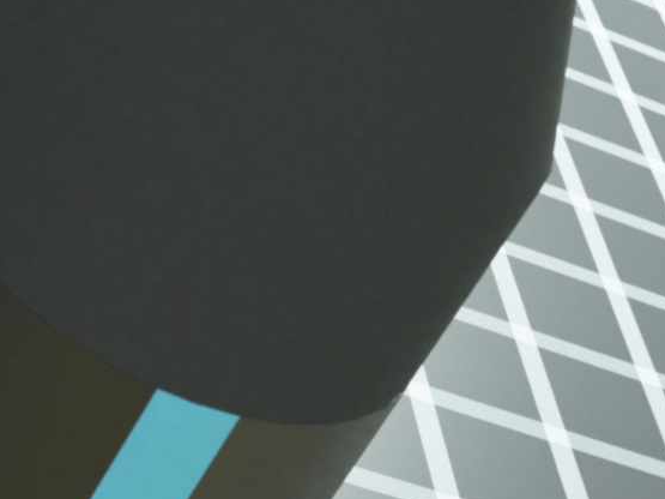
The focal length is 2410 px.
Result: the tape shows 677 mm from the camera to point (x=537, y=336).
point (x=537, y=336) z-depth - 677 mm
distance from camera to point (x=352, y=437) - 320 mm
